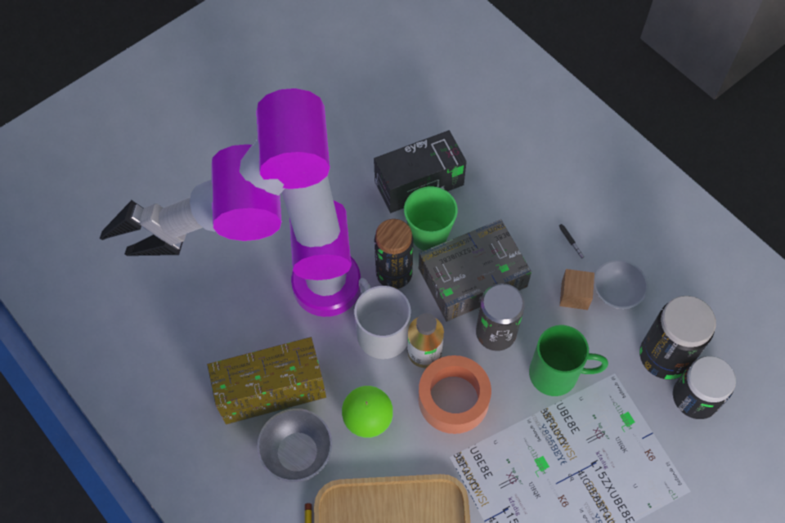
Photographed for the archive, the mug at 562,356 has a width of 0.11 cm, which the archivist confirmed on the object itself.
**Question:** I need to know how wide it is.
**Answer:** About 0.11 m, going by the photo. Is 0.11 cm a typo?

